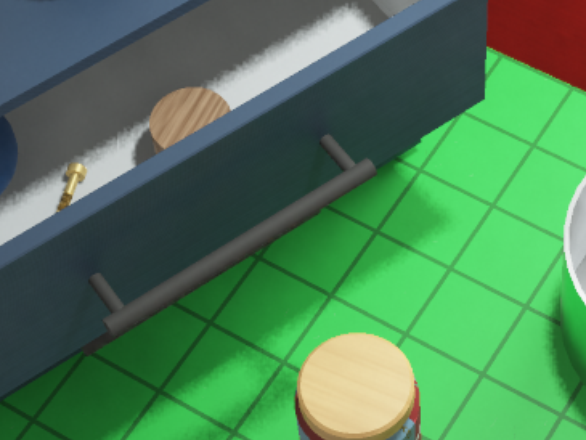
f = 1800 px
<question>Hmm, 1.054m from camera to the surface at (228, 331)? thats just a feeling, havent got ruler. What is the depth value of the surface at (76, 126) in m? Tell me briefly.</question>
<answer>Maybe 1.079m.</answer>
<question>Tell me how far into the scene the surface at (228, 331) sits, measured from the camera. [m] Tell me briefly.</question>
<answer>Estimated at 1.151m.</answer>
